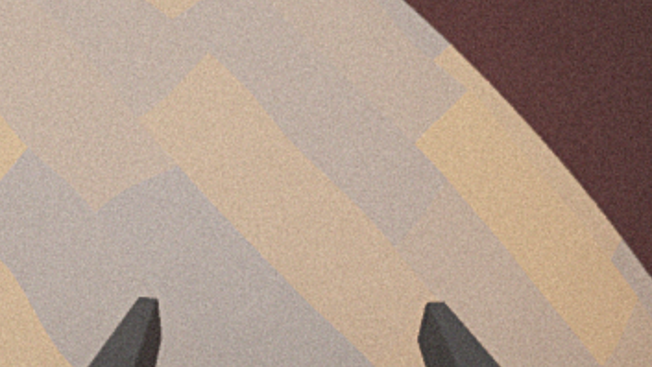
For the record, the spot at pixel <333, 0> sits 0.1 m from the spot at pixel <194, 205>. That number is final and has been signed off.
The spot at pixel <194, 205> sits 0.17 m from the camera.
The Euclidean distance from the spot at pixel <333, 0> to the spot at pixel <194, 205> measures 0.1 m.
